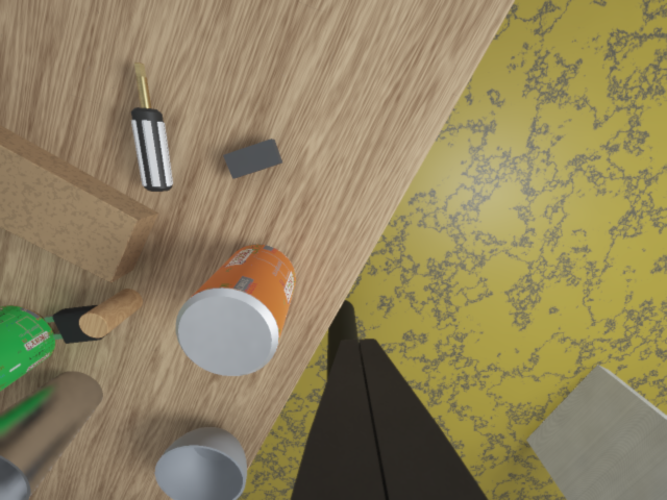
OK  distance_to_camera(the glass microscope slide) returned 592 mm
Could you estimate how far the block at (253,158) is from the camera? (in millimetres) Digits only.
259

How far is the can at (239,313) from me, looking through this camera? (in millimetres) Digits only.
200

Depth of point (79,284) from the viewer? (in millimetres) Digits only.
314

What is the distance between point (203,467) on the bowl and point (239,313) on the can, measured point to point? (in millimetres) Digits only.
324

